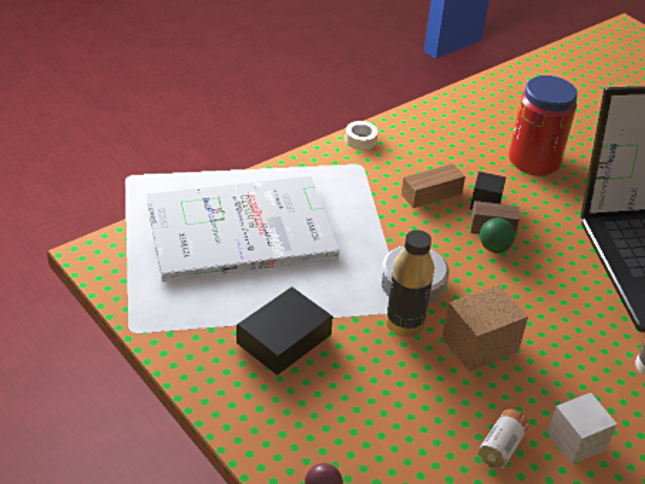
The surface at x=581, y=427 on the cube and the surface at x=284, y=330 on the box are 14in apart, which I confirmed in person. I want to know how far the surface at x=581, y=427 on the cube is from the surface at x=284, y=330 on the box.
It comes to 14in.
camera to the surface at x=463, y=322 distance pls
45.6in.
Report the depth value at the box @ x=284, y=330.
The depth is 46in.
